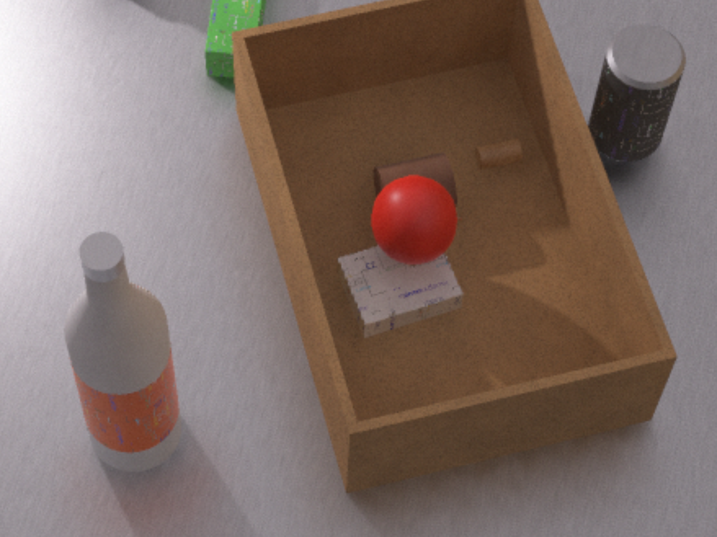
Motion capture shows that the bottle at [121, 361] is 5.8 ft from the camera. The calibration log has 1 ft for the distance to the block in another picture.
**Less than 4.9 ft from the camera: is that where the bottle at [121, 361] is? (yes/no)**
no

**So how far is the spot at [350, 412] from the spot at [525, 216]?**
Straight line: 1.3 ft.

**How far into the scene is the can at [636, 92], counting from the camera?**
6.8 ft from the camera.

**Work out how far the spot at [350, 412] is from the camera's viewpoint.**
It's 6.1 ft away.

